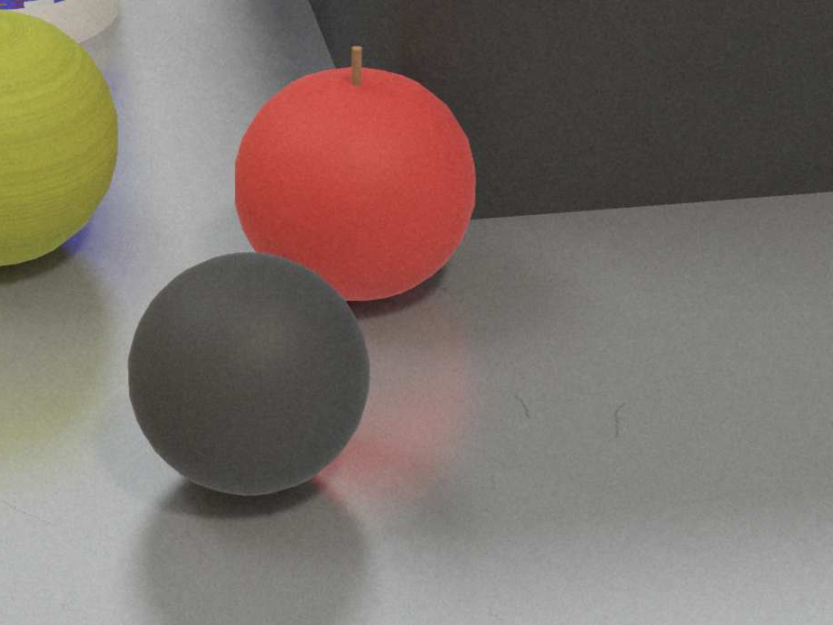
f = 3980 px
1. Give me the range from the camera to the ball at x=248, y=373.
Its depth is about 90.3 cm.
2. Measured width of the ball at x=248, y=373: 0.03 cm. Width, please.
I think there's been a mix-up: it looks like 5.6 cm, not 0.03 cm.
